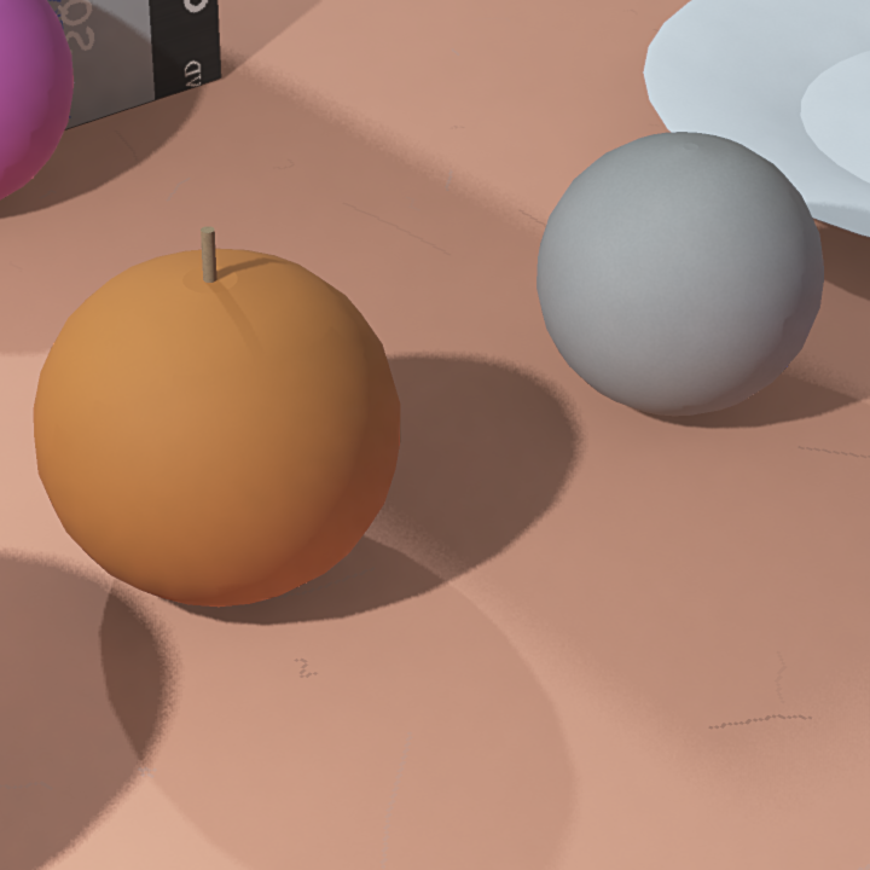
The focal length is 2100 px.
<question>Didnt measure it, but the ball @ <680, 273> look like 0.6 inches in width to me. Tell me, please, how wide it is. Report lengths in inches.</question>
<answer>2.3</answer>
